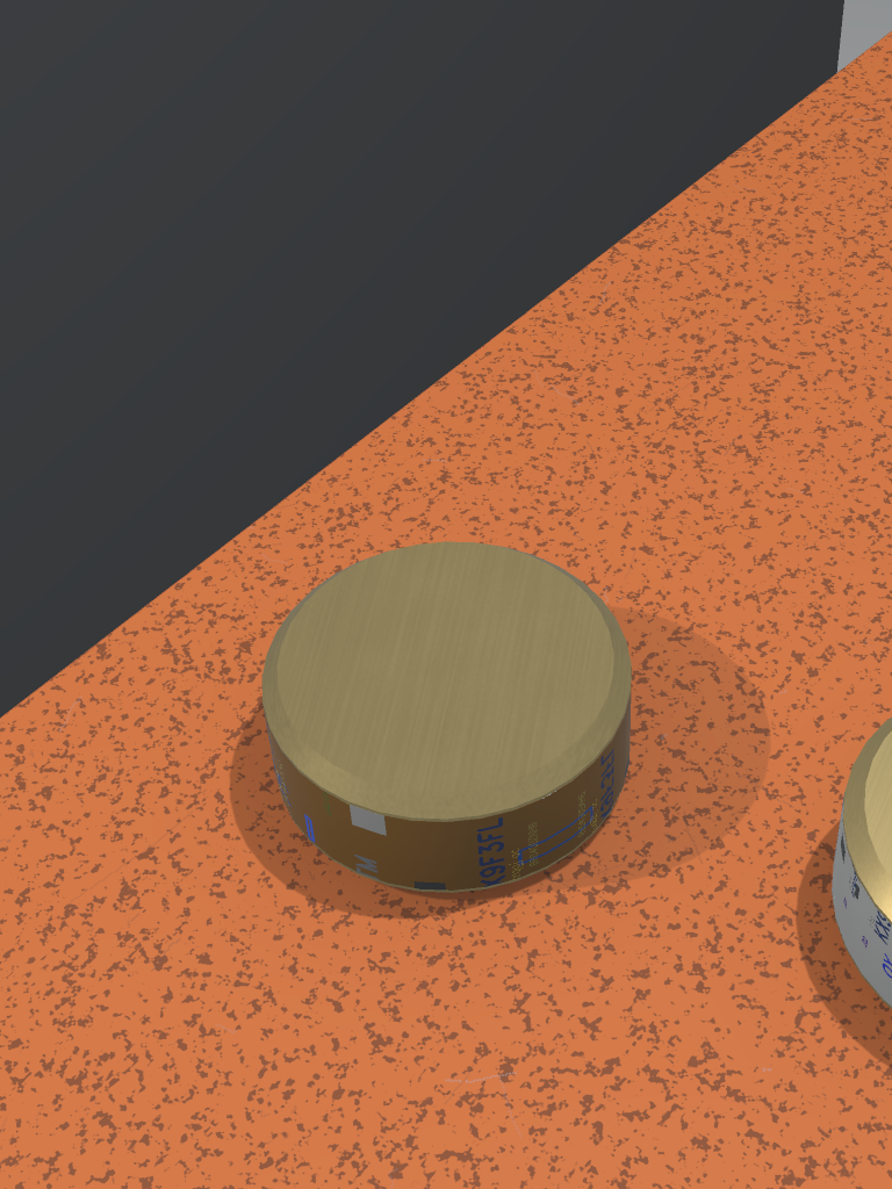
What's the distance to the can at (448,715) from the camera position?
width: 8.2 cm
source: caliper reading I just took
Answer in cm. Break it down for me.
Actual size = 8.2 cm (your figure)
Edges: (265, 717), (630, 717)
Apparent size = 630 - 265 = 365 px
Focal length ≈ 1940 px
Depth = focal length · actual size / apparent size = 1940 · 8.2 / 365 = 43.6 cm
